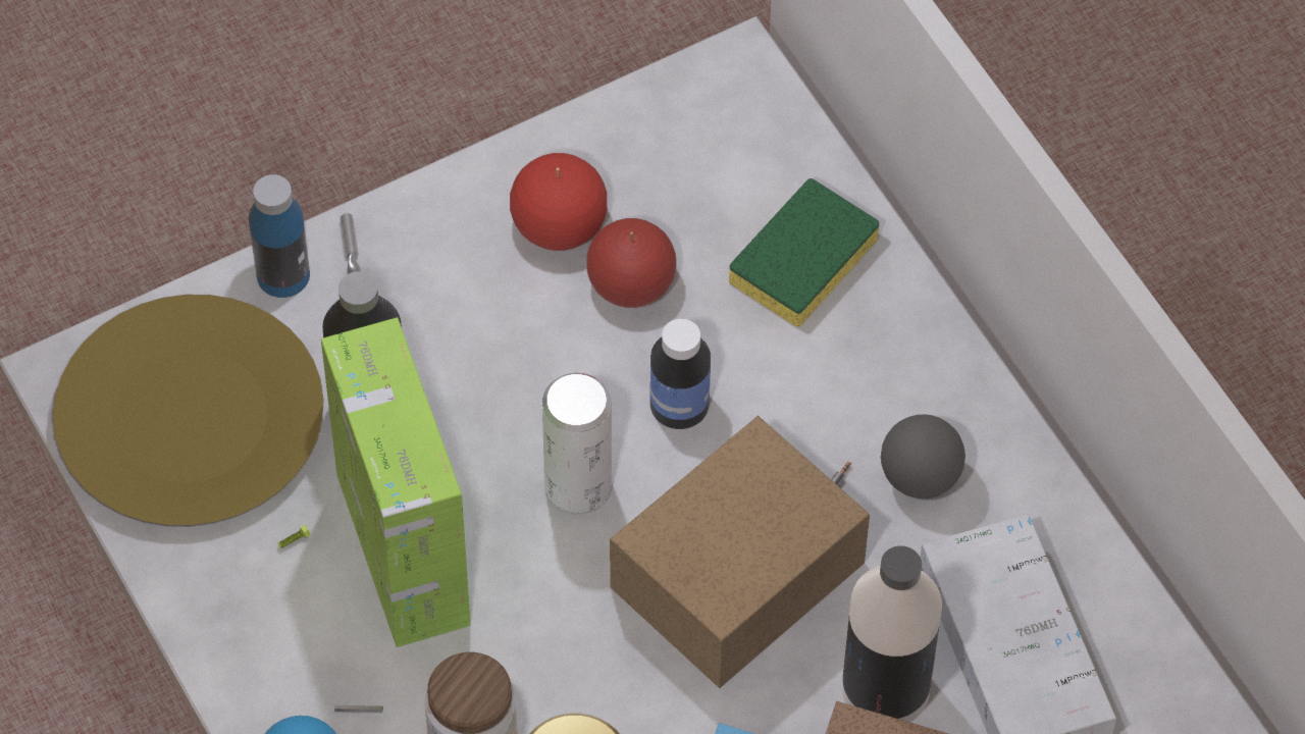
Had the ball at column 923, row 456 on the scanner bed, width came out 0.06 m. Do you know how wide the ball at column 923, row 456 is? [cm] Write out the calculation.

Actual span = 6.0 cm (your figure)
So the width is 6.0 cm.
